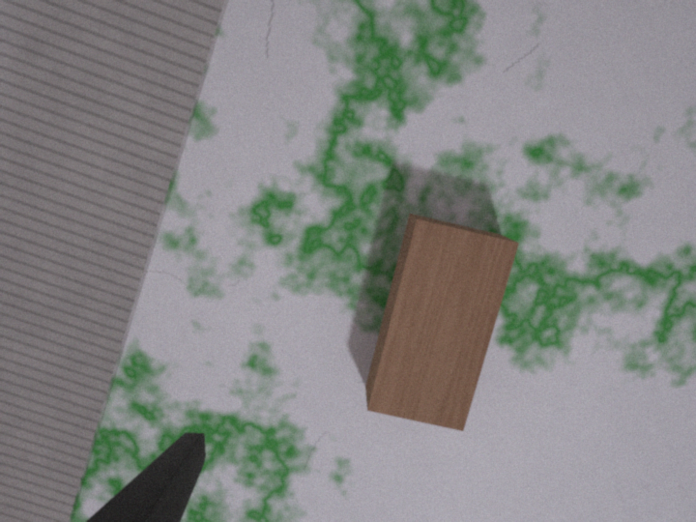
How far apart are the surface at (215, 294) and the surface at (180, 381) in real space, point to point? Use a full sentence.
The Euclidean distance from the surface at (215, 294) to the surface at (180, 381) measures 3.9 centimetres.

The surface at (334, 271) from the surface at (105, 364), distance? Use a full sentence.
In the real scene, the surface at (334, 271) and the surface at (105, 364) are separated by 86.9 centimetres, point to point.

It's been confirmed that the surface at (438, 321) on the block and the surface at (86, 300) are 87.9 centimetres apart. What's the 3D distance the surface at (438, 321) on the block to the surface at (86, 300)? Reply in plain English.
Straight-line distance, the surface at (438, 321) on the block to the surface at (86, 300): 87.9 centimetres.

